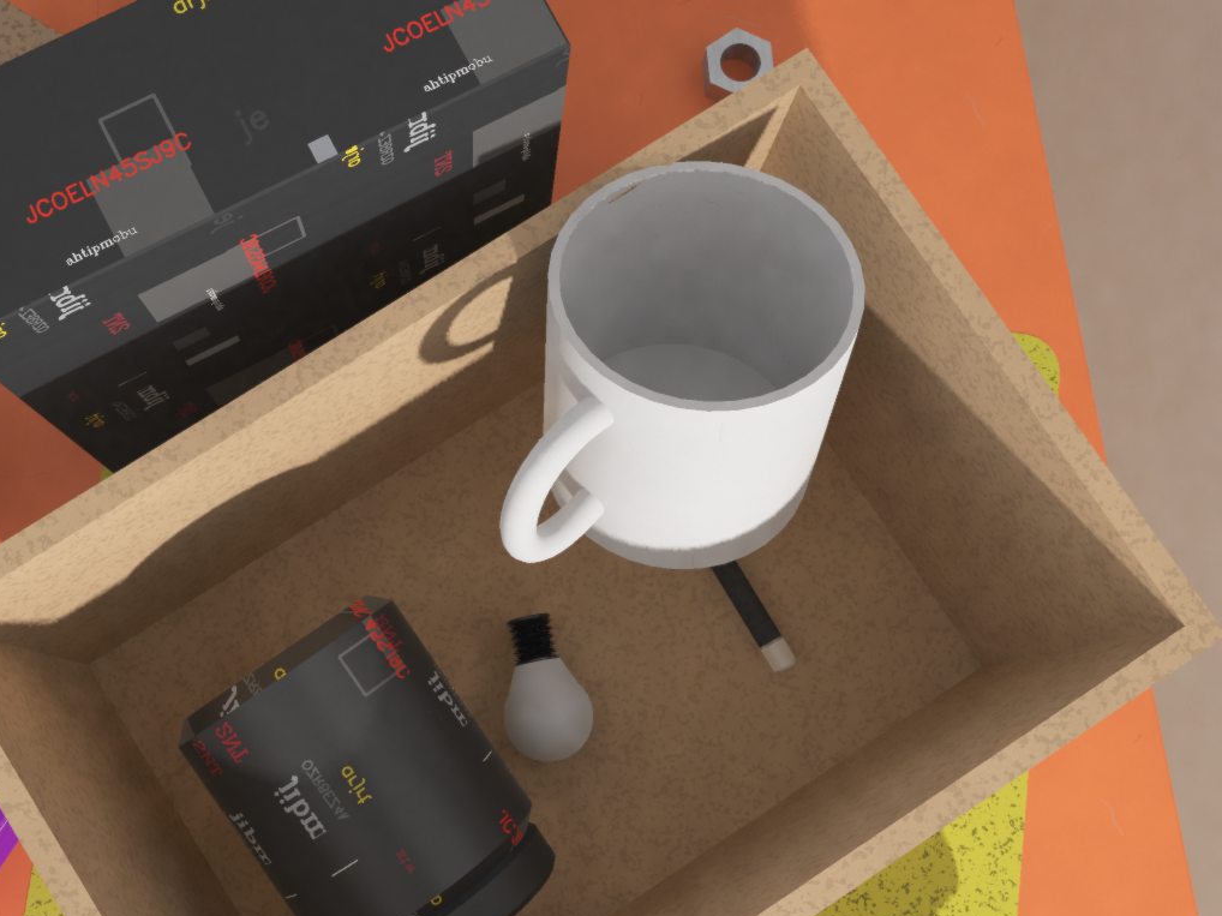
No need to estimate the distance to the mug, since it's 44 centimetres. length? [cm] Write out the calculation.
Distance from the camera = 44.0 cm (given)
Opposite edges: (652, 565), (730, 163)
Size in pixels = √((730 − 652)² + (565 − 163)²) = 409 px
Focal length ≈ 1510 px
Physical size = distance from the camera × size in pixels / focal length = 44.0 × 409 / 1510 = 11.9 cm
